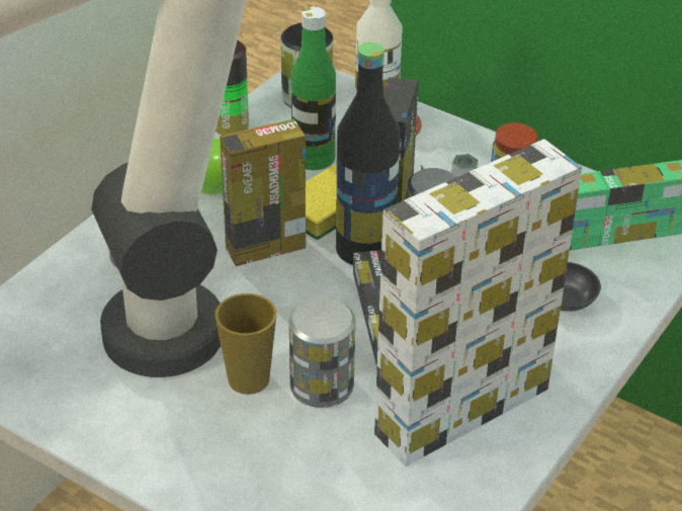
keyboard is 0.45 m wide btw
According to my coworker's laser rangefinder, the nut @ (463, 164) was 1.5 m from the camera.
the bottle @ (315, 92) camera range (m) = 1.43
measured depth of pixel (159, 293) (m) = 1.21
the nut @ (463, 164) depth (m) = 1.5
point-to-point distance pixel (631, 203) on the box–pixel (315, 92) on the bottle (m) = 0.33
